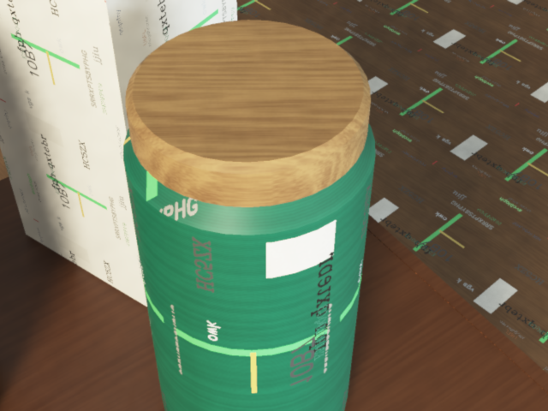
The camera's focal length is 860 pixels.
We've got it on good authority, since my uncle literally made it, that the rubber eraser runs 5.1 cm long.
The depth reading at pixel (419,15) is 136 cm.
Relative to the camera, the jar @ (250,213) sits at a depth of 21 cm.
